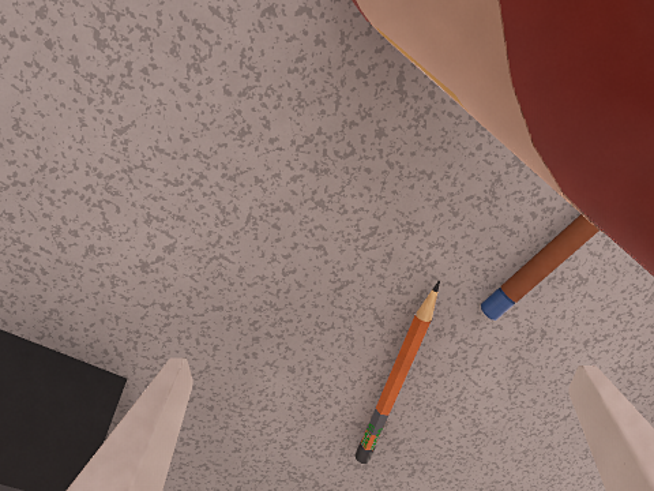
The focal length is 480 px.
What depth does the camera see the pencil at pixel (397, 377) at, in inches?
8 in
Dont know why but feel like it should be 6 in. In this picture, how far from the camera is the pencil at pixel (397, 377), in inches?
8 in
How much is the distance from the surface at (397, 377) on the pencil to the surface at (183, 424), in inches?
4 in
